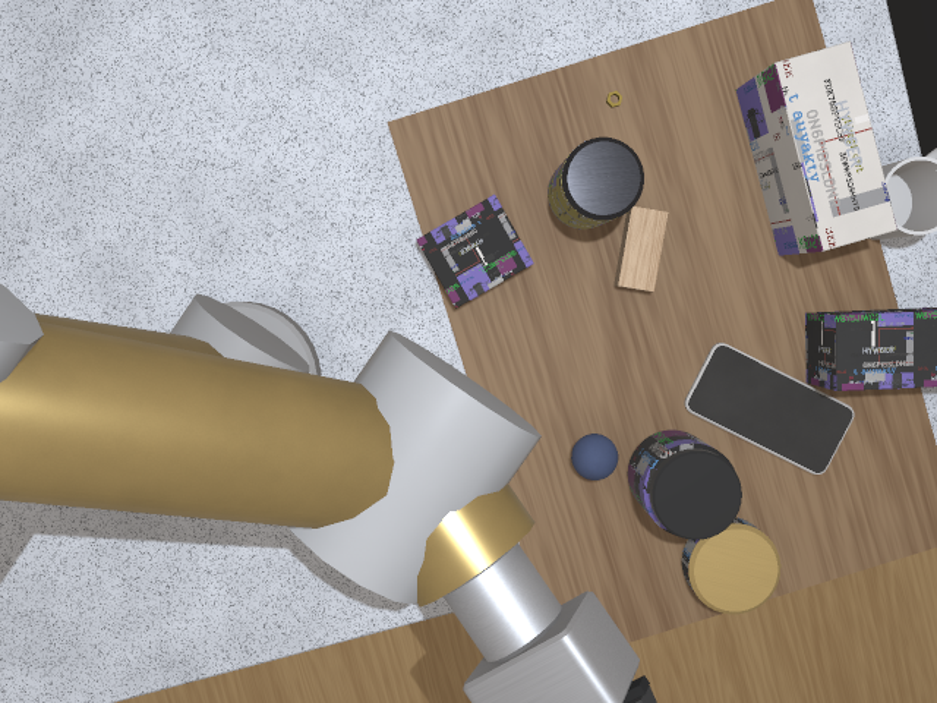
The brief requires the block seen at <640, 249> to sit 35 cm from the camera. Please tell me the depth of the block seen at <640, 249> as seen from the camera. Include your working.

Real span ≈ 7.1 cm
Opposite edges: (634, 287), (647, 209)
Apparent span = √((647 - 634)² + (287 - 209)²) = 79 px
Focal length ≈ 940 px
Depth = focal length × real span / apparent span = 940 × 7.1 / 79 = 84.5 cm
